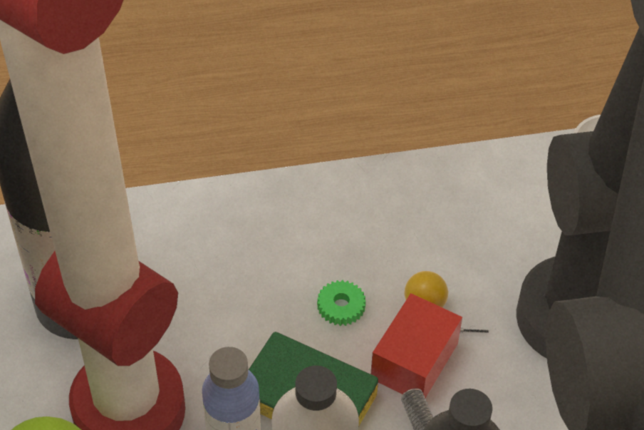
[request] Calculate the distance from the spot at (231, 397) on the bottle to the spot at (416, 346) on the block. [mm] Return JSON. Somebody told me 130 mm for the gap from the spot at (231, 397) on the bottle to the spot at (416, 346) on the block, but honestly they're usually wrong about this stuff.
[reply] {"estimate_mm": 187}
